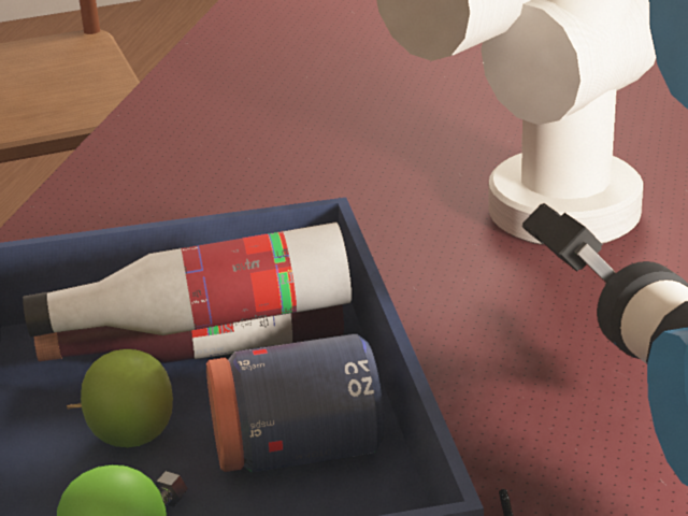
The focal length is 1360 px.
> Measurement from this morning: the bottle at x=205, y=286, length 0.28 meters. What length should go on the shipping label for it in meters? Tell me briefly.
It's 0.28 meters long.
